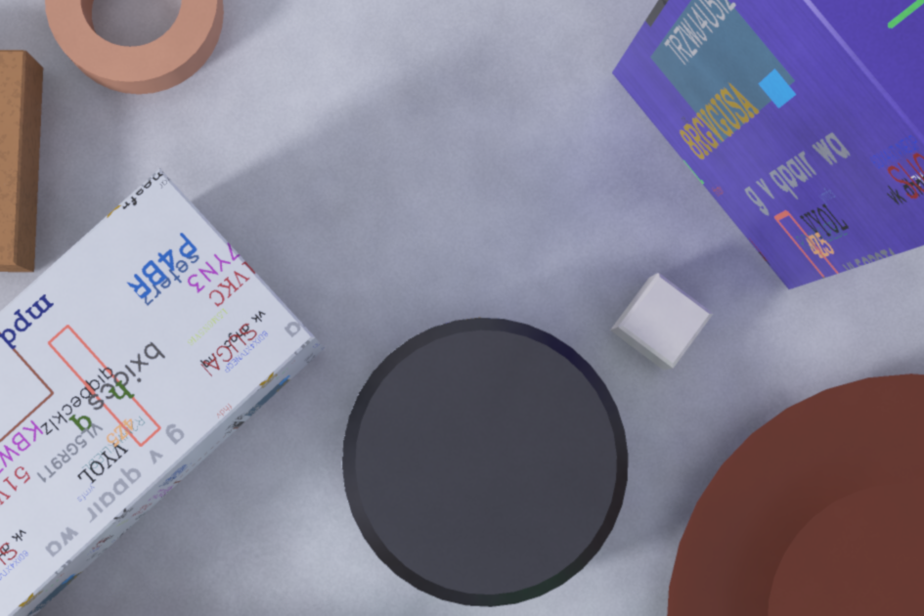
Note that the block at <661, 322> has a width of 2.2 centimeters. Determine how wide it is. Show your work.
True size = 2.2 cm (your figure)
There's nothing to calculate: the width is 2.2 cm.
